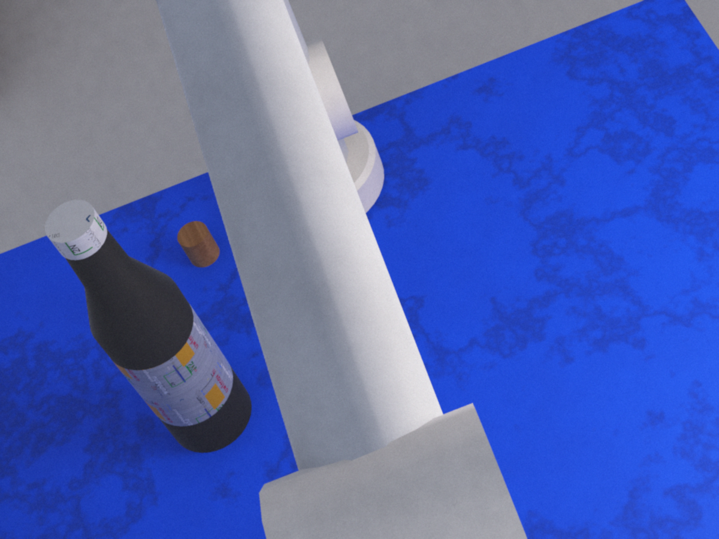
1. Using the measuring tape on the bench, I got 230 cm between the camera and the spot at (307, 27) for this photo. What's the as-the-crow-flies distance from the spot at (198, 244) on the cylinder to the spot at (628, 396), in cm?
approximately 37.1 cm
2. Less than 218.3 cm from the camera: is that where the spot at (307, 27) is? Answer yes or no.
no
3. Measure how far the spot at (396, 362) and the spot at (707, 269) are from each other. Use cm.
approximately 50.9 cm
